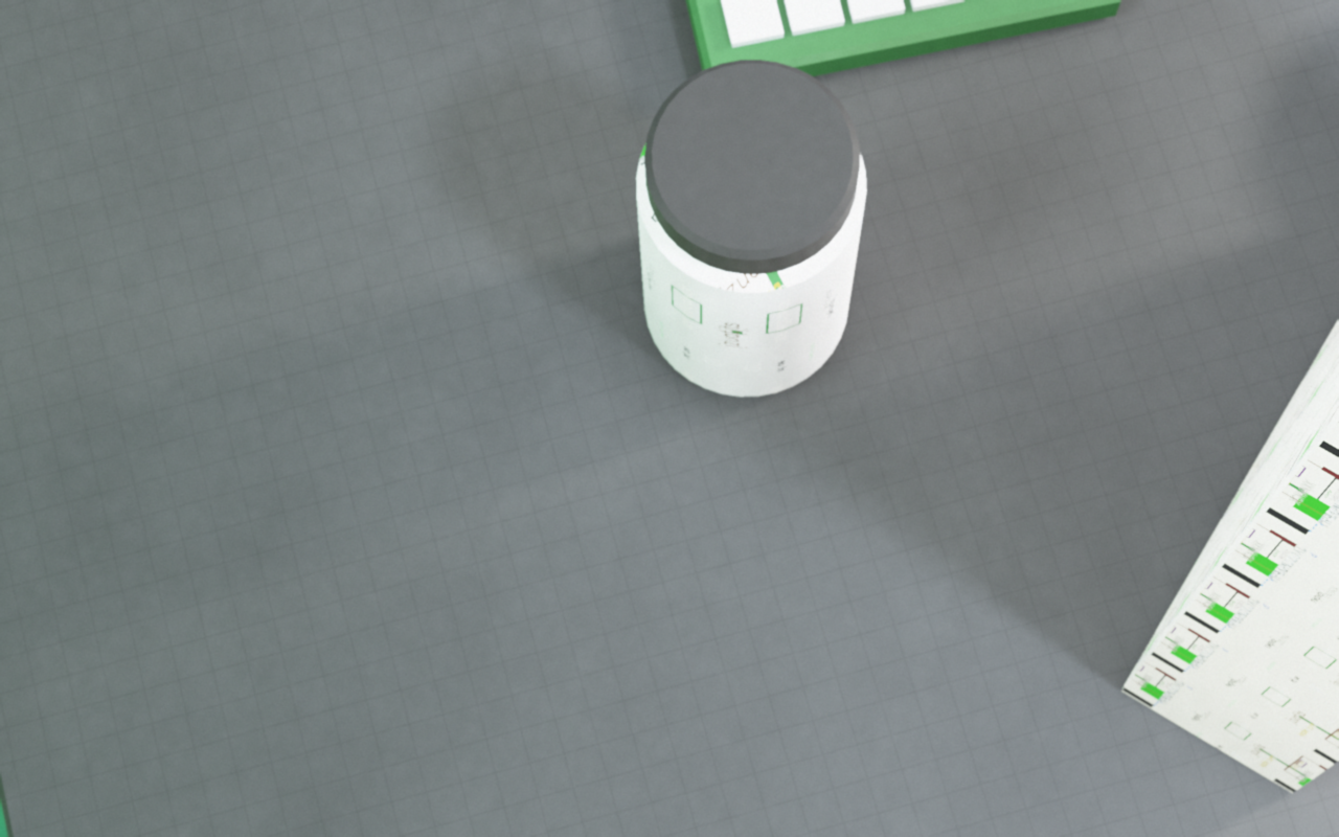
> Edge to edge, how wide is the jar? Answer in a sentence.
I'd say 5.8 centimeters.
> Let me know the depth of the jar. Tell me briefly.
Somewhere near 67 centimeters.
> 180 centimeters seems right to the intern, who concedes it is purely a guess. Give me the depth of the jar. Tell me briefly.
Estimated at 67 centimeters.
